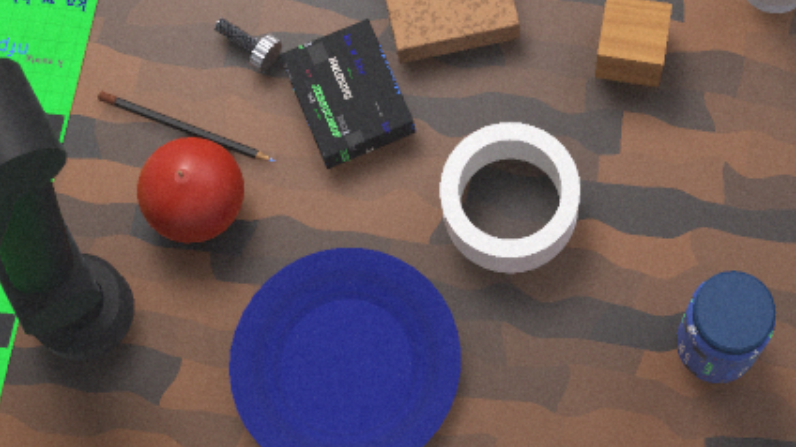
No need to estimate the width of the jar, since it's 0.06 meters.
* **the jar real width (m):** 0.06
